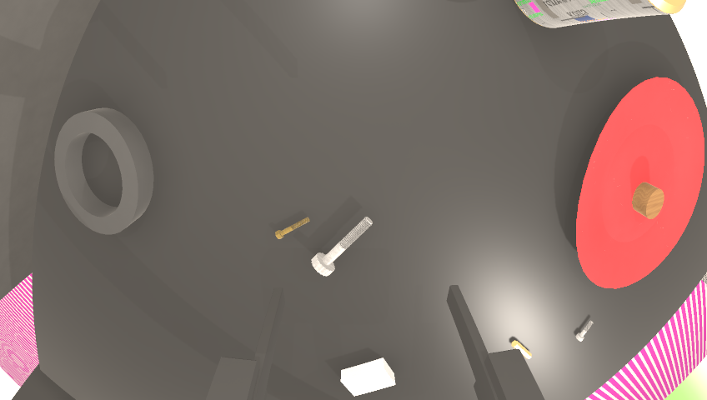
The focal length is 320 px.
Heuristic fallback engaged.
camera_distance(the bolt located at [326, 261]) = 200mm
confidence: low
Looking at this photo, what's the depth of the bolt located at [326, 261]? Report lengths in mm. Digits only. 244
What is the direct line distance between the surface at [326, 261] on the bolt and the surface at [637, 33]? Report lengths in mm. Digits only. 357
